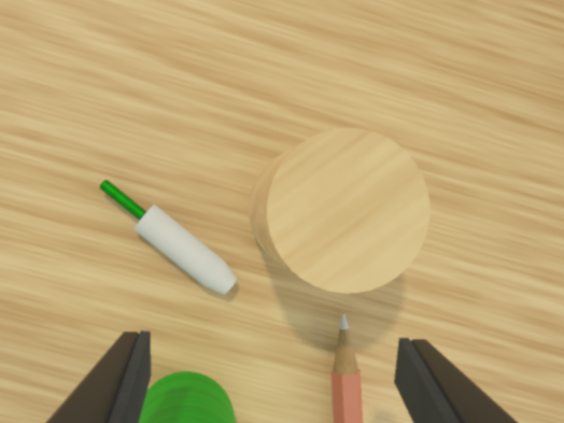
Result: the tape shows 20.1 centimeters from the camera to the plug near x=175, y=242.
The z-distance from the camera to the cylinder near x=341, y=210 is 16.5 centimeters.
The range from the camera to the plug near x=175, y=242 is 20.1 centimeters.
